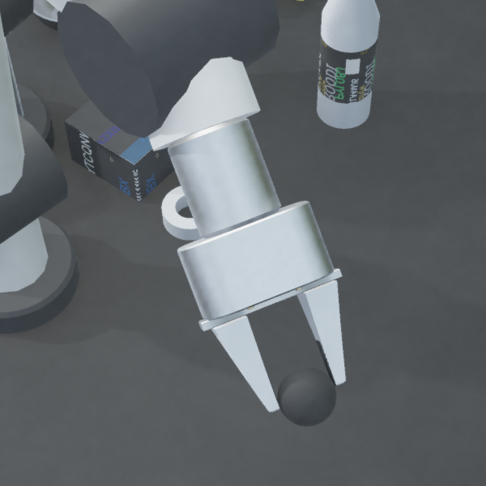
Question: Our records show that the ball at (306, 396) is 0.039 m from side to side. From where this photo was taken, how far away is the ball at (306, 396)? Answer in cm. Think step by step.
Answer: Physical span = 3.9 cm (your figure)
Edge pixels: (277, 396), (335, 396)
Span in the image = 335 - 277 = 58 px
Focal length ≈ 1130 px
Depth = focal length · physical span / span in the image = 1130 · 3.9 / 58 = 76.0 cm
